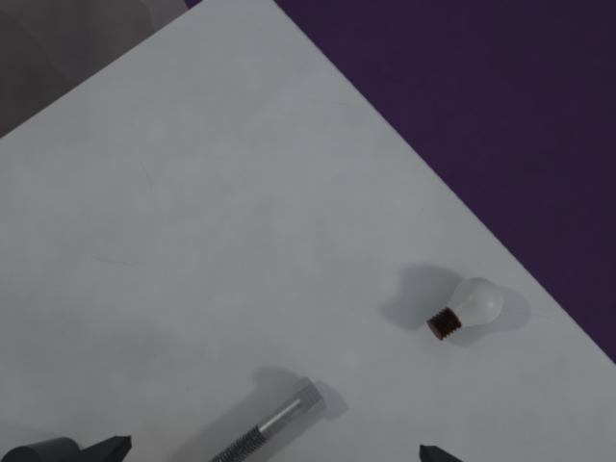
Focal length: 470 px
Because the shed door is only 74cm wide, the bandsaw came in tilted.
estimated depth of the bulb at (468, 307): 22cm
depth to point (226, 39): 30cm
